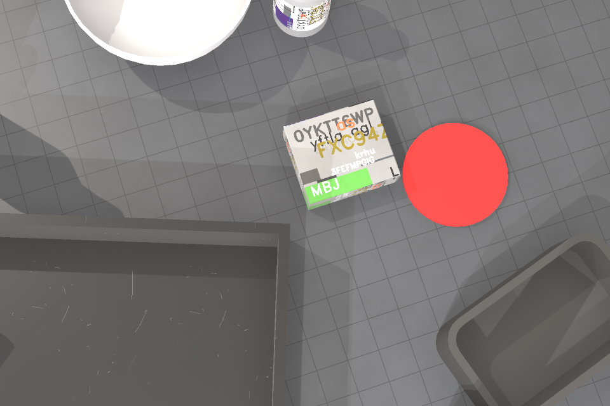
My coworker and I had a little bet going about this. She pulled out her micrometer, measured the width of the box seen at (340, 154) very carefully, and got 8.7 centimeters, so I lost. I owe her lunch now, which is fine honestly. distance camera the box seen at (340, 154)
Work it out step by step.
Real size: about 8.7 cm, as given
Opposite edges: (294, 168), (387, 138)
Size in pixels = sqrt((387 - 294)^2 + (168 - 138)^2) = 98 px
Focal length: about 890 px
Depth = focal length * real size / size in pixels = 890 * 8.7 / 98 = 79.0 cm
